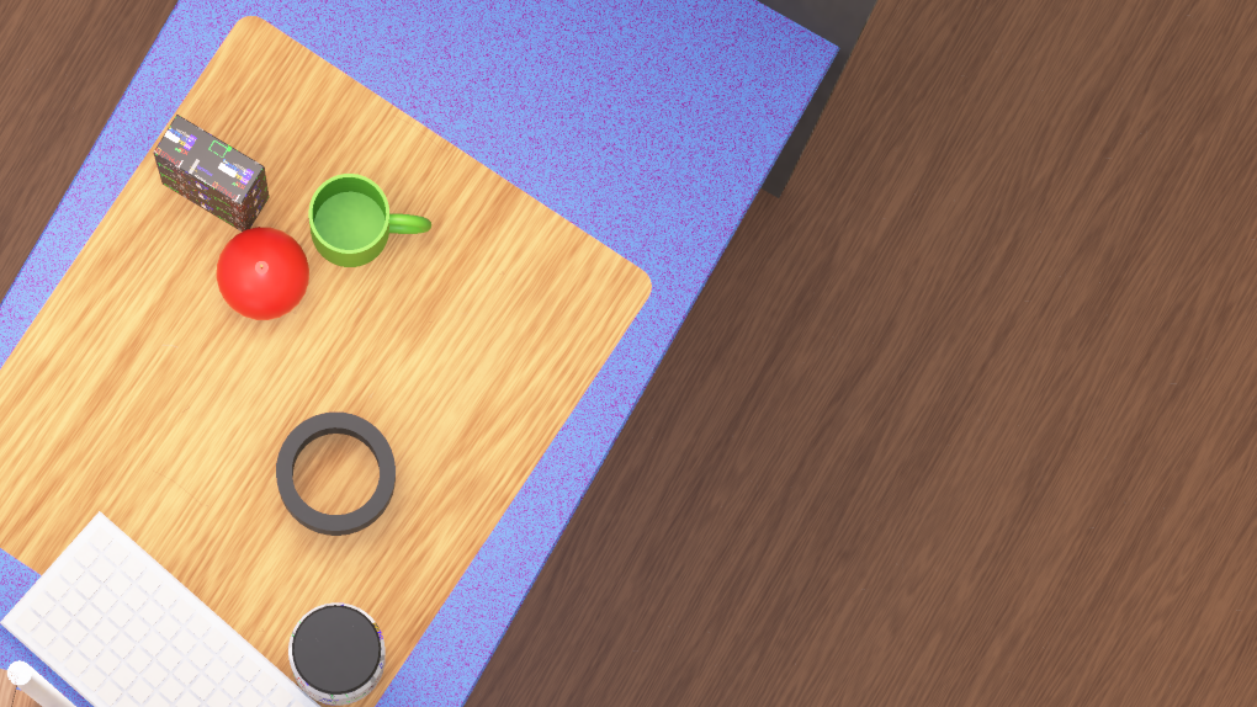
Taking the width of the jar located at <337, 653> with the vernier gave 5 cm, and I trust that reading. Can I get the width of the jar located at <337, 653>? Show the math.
Real size = 5.0 cm, as given
Answer: 5.0 cm
